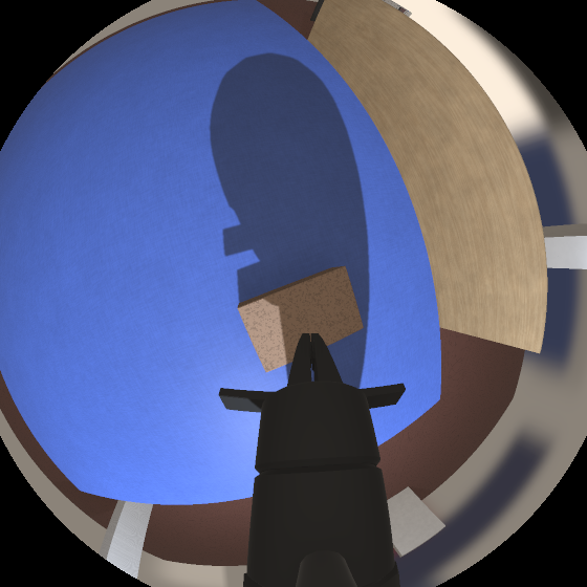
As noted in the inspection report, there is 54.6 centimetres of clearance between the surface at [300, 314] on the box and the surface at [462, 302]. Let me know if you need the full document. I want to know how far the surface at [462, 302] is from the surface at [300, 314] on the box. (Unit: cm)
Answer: 54.6
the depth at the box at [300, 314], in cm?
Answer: 17.9
